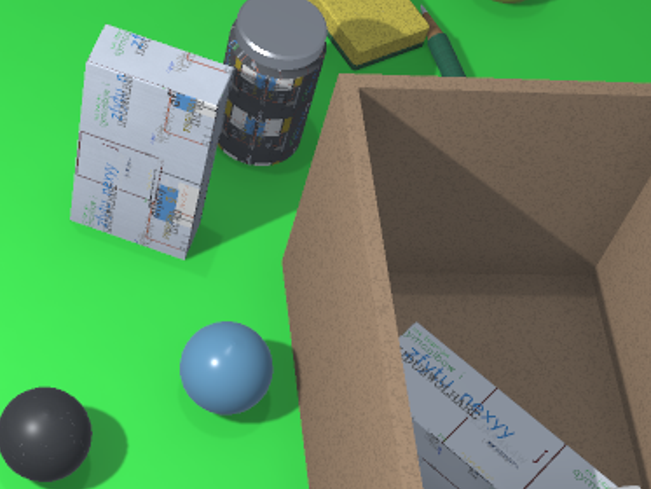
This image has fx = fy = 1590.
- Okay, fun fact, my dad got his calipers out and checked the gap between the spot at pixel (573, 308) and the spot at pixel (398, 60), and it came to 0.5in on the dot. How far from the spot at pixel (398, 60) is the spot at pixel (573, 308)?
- That 0.5in doesn't fit this picture. I'd estimate 10.8in.
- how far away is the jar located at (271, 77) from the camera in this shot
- 46.9in
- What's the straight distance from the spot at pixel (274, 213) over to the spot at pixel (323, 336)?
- 7.7in
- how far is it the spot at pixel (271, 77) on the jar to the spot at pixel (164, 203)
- 4.9in
